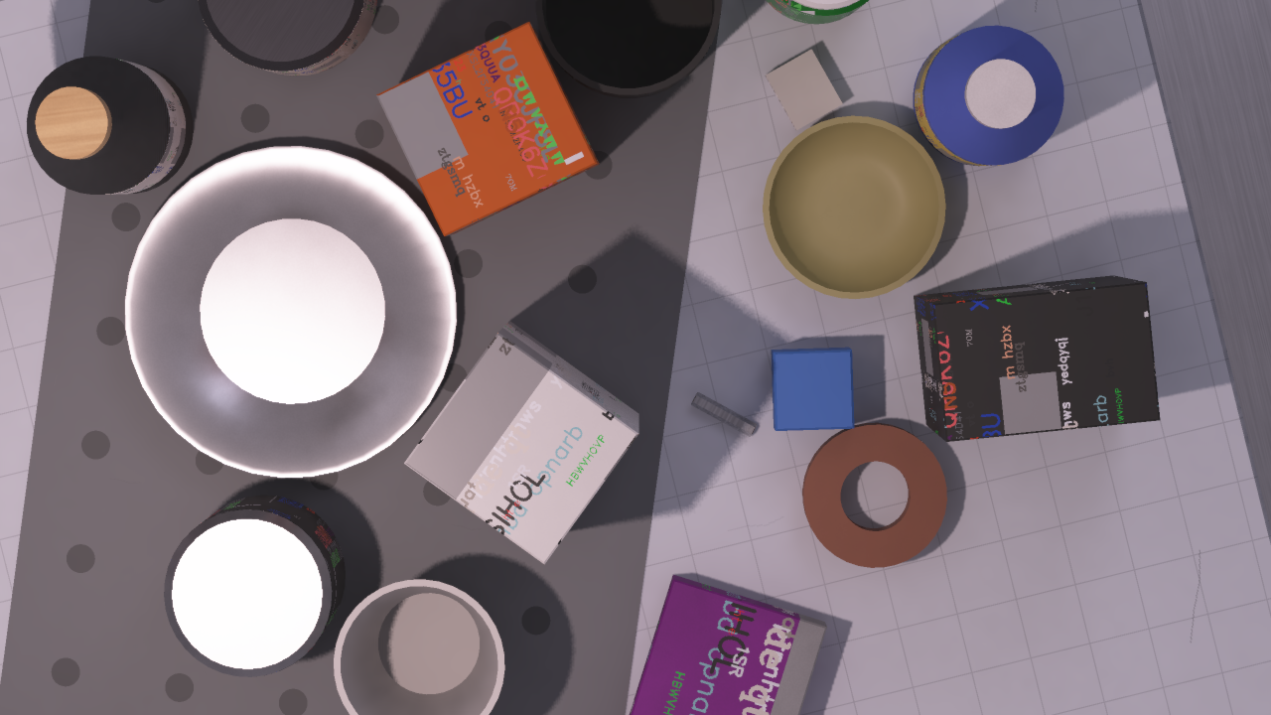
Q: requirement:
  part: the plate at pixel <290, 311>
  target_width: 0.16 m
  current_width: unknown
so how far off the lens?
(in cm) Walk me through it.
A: Actual span: about 15.1 cm
Edge pixels: (134, 259), (447, 364)
Span in pixels = sqrt((447 - 134)^2 + (364 - 259)^2) = 330 px
Focal length: about 5050 px
Distance = focal length * actual span / span in pixels = 5050 * 15.1 / 330 = 231.1 cm
